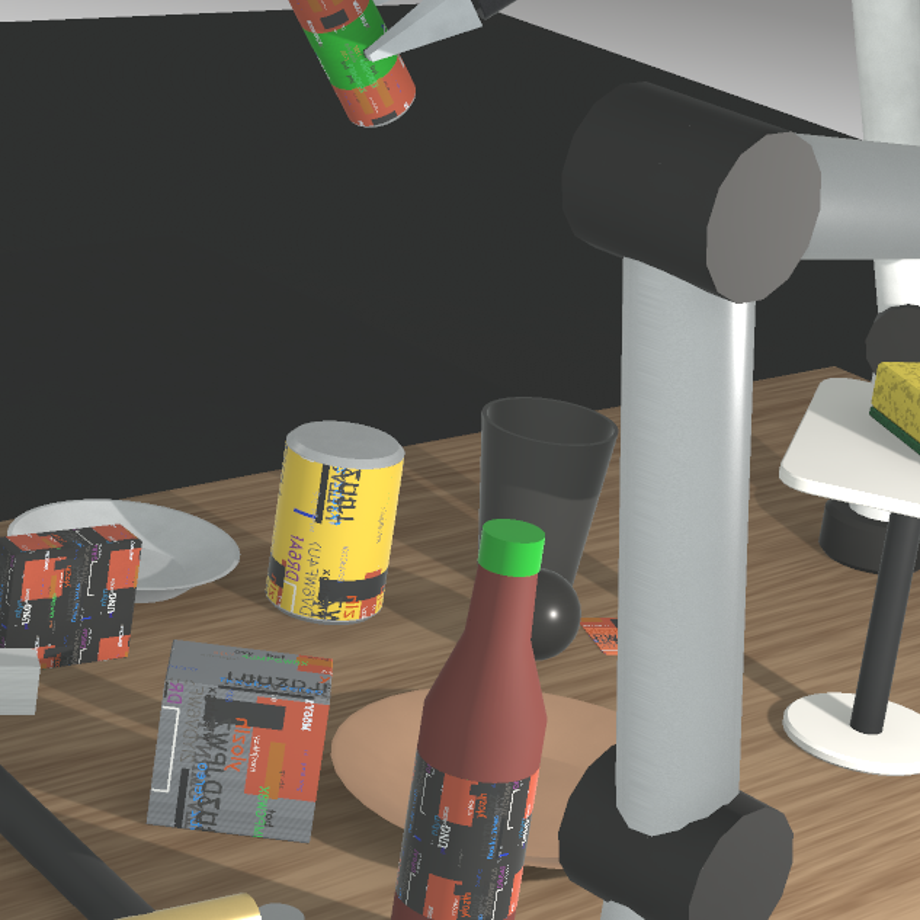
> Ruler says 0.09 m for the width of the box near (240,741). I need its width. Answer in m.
0.09 m
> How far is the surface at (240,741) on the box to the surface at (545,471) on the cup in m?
0.42 m
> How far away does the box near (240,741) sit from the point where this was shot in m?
1.66 m
